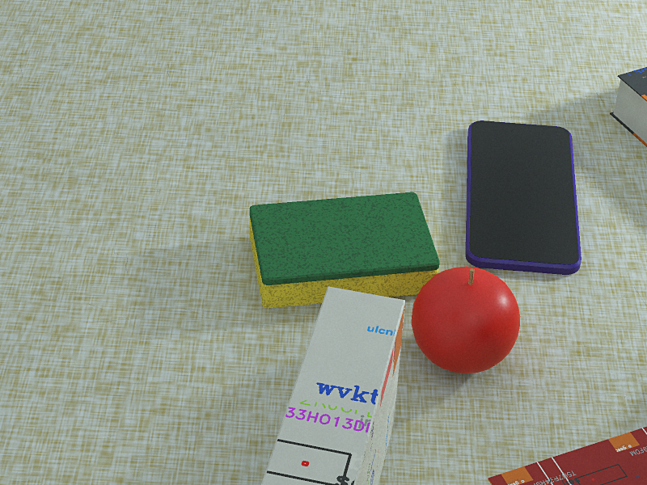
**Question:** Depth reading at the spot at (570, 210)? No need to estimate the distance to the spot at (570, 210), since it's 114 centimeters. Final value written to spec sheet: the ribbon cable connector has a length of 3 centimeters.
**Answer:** 114 centimeters

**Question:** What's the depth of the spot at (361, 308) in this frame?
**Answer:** around 88 centimeters

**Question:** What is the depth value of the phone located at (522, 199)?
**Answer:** around 115 centimeters

